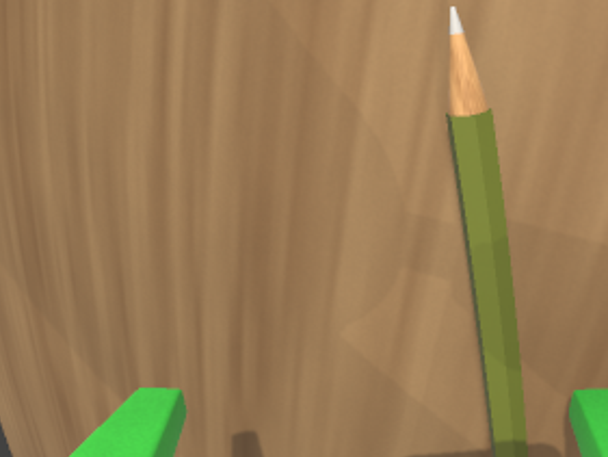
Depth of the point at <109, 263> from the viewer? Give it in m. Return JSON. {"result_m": 0.159}
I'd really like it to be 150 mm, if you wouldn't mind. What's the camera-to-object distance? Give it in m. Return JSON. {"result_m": 0.159}
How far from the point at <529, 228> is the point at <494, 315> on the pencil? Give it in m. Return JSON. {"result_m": 0.016}
